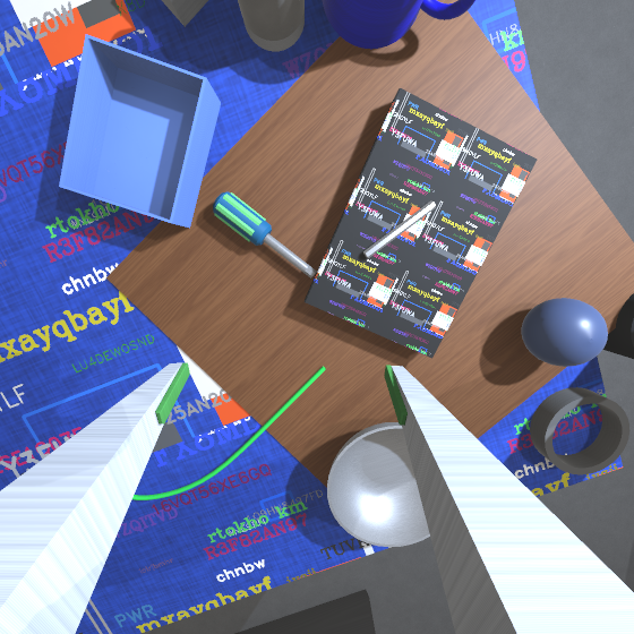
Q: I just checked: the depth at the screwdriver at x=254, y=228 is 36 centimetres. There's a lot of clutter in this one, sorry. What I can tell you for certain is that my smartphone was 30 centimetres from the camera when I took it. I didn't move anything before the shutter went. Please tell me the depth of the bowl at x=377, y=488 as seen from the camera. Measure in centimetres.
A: 45
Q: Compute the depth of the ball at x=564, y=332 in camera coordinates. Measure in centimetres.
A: 34.5
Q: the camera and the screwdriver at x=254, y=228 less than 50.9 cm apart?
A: yes
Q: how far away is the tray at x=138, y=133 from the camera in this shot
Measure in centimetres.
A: 36.5
